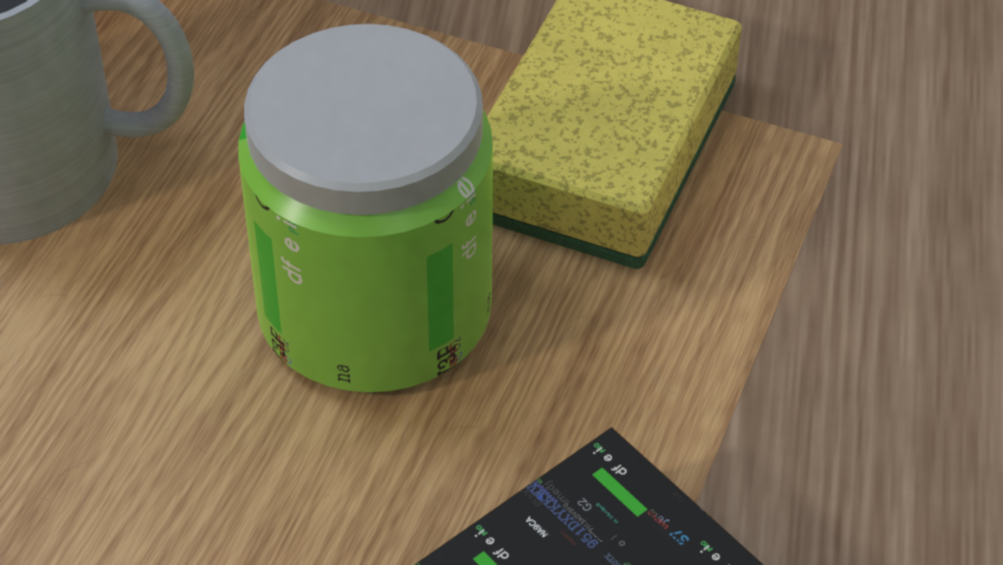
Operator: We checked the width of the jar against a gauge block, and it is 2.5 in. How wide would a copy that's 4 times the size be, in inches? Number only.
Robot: 10
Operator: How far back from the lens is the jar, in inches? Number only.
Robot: 21
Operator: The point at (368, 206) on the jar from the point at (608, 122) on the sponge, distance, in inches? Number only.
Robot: 4.4
